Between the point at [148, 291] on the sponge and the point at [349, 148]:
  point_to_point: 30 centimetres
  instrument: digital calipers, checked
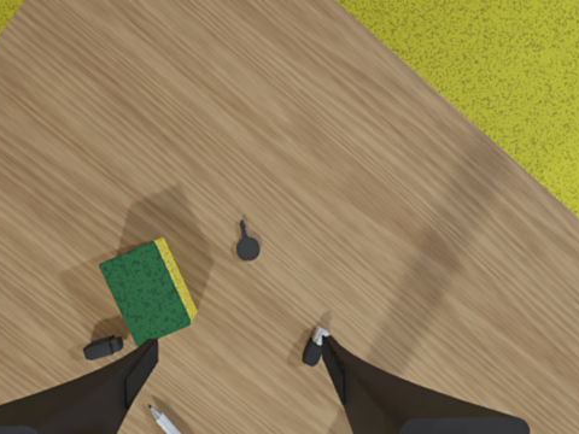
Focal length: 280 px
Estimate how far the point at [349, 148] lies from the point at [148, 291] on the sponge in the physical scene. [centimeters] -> 30 centimetres
